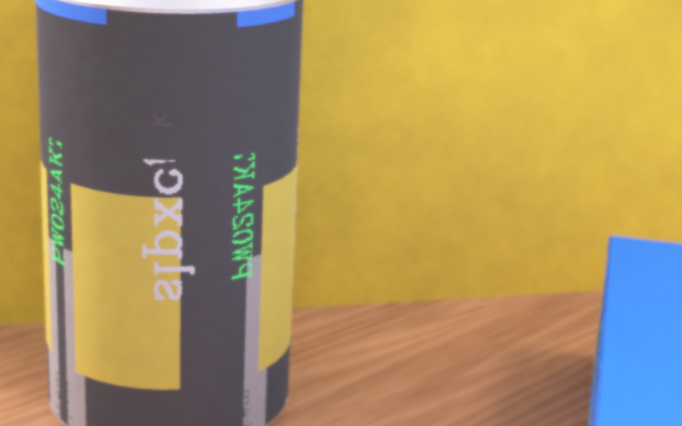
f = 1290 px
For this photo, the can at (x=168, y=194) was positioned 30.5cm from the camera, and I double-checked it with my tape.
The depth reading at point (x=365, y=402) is 36.8cm.
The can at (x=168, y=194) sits 30.5cm from the camera.
